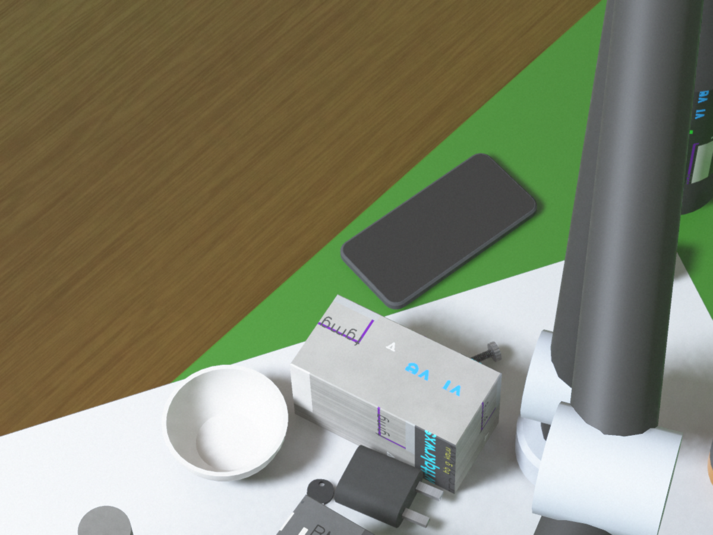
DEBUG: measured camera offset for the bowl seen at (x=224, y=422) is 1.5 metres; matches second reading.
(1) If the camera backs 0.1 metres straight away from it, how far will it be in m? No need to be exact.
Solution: That comes to 1.6 metres.
